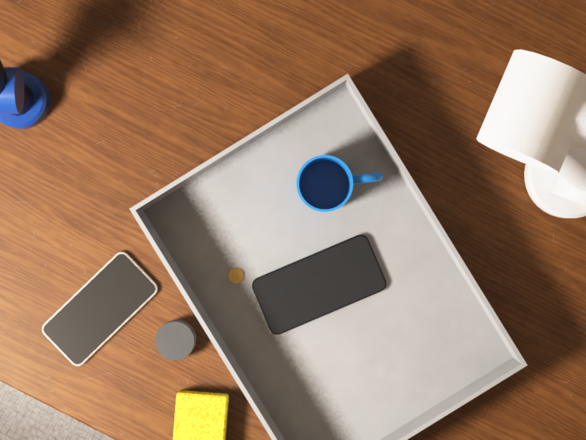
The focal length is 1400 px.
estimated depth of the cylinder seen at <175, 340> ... 1.7 meters
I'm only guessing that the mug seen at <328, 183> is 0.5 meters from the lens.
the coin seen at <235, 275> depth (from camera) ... 1.7 meters
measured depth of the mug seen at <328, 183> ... 1.7 meters
